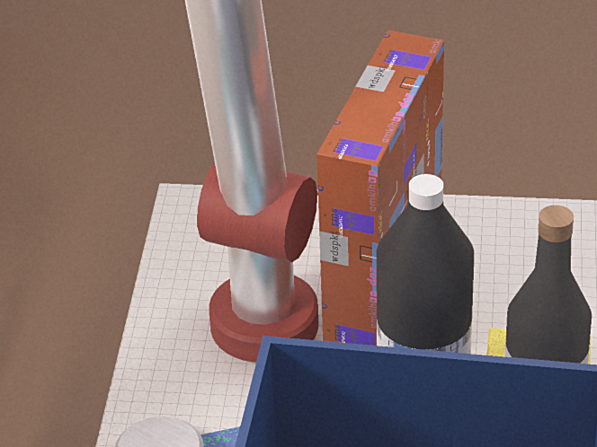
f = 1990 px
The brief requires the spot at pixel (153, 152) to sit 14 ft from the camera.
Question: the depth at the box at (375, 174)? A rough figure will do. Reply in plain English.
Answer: 6 ft.

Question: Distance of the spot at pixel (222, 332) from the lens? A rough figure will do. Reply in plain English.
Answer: Its depth is about 7 ft.

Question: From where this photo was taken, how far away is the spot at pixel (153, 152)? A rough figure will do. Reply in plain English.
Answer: Roughly 11 ft.

